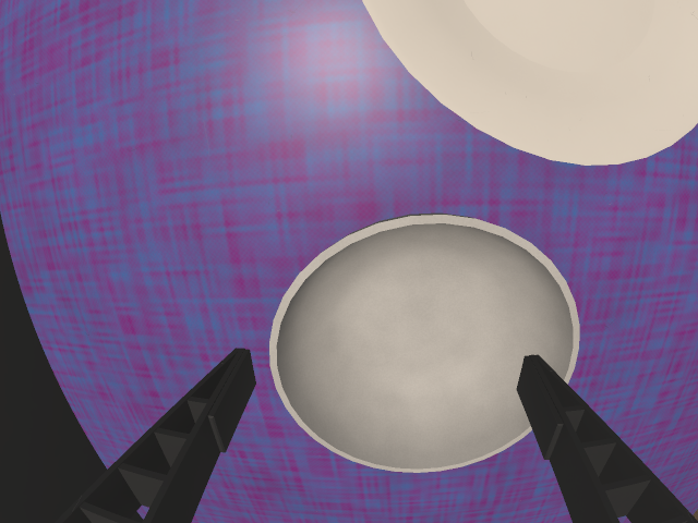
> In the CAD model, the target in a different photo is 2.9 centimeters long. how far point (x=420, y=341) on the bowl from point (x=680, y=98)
Approximately 17.1 centimeters
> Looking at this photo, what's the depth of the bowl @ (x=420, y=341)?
Approximately 18.4 centimeters
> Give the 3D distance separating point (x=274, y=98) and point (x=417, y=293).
Approximately 10.7 centimeters
